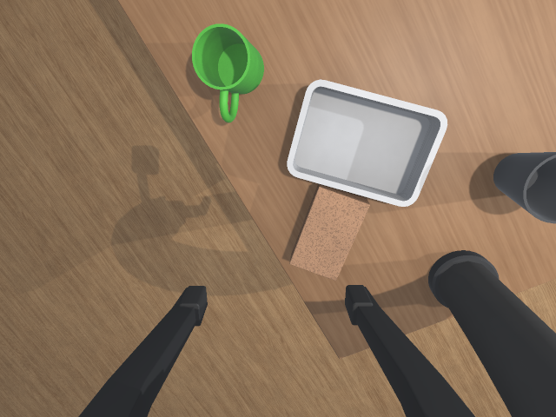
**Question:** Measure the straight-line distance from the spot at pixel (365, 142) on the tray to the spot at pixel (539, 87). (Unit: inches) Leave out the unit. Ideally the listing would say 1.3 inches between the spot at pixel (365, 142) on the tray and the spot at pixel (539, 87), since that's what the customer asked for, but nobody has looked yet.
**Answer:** 8.5

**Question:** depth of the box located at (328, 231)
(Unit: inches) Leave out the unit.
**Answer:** 17

